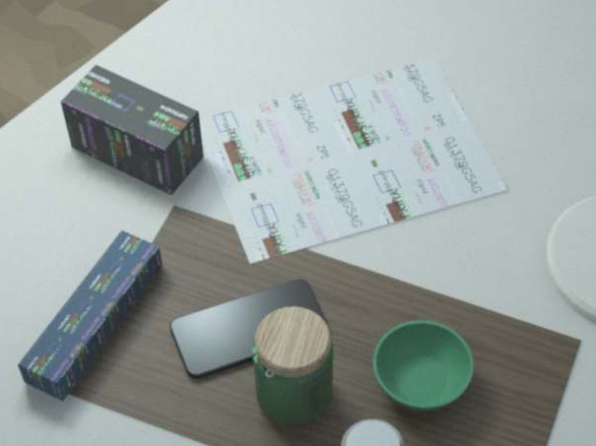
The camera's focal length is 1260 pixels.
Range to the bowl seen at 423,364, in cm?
124.3

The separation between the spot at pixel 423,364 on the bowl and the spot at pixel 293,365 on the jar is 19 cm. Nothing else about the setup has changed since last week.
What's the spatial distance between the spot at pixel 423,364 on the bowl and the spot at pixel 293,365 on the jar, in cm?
19

